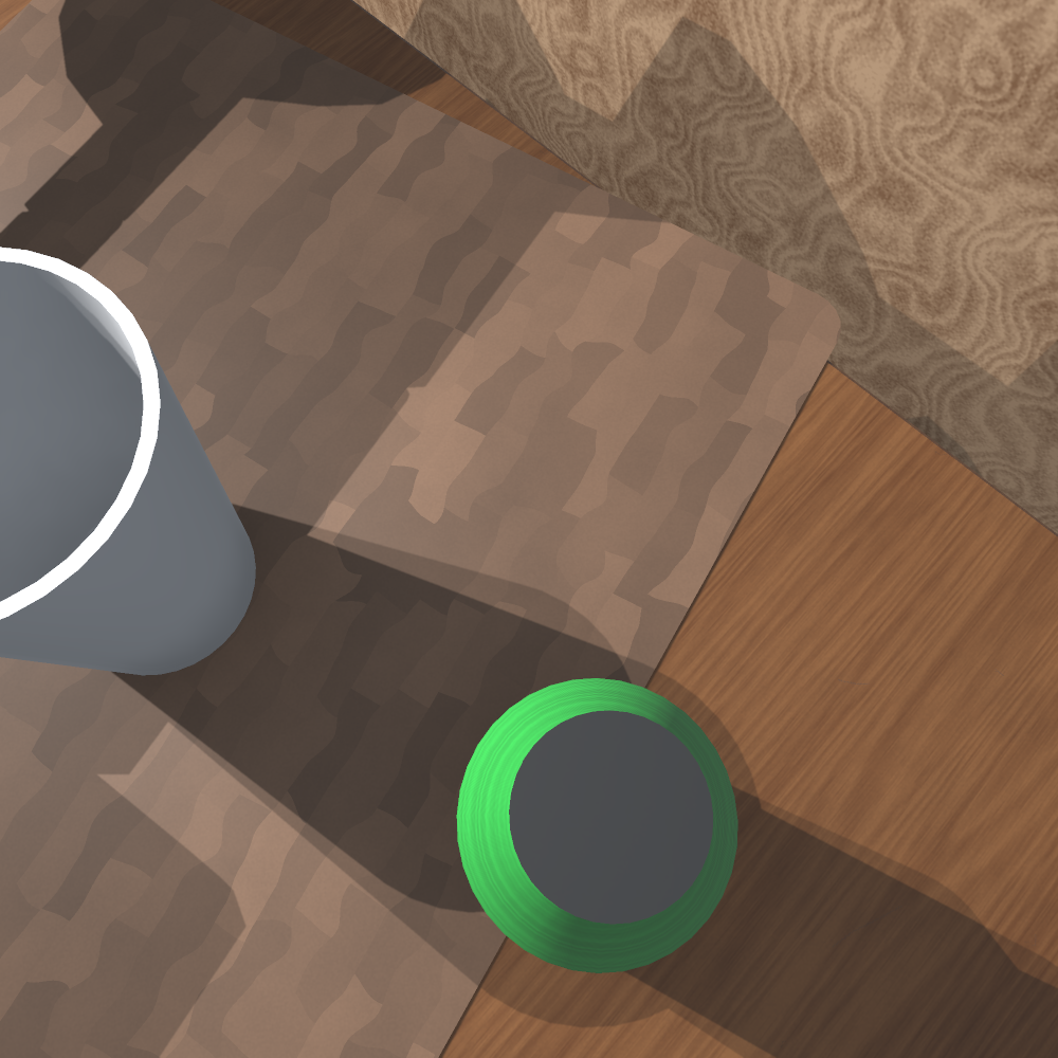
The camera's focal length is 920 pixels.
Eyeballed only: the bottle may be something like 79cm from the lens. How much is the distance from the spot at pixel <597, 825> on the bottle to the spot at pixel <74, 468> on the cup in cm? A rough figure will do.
It comes to 17cm.

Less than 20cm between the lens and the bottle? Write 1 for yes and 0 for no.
1

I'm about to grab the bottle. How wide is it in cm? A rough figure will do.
I'd estimate 5cm.

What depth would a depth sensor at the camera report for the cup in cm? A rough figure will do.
Around 24cm.

